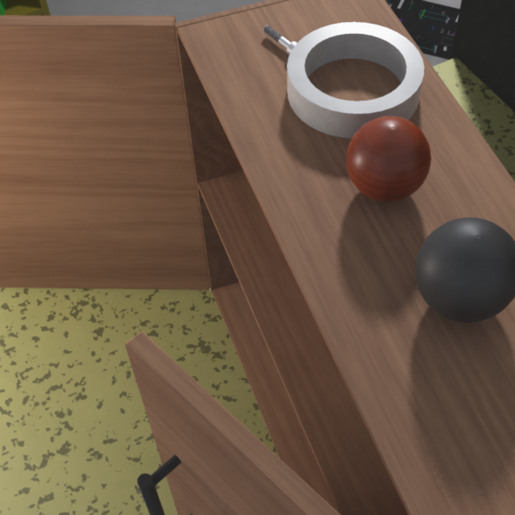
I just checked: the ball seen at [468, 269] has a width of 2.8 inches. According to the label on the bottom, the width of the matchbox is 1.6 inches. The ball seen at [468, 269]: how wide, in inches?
2.8
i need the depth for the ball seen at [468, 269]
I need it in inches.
21.7
